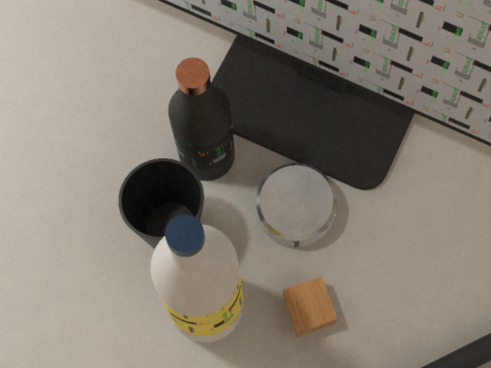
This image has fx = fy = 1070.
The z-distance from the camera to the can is 1.123 m.
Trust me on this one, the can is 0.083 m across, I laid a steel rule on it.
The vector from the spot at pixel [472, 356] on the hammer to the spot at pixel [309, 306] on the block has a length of 0.173 m.
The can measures 0.083 m across.
